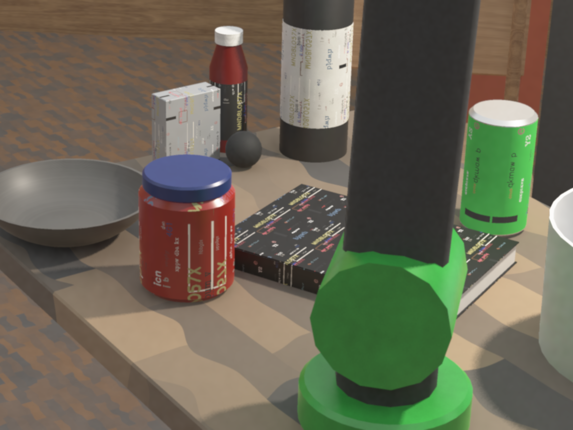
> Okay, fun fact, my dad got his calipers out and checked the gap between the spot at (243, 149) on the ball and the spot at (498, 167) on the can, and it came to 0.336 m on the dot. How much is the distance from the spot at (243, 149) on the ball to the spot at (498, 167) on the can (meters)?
0.336 m
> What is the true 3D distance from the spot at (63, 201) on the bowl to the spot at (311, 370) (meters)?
Around 0.502 m
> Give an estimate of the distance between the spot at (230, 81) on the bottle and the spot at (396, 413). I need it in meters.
Around 0.687 m
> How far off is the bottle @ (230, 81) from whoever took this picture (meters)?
Around 1.743 m
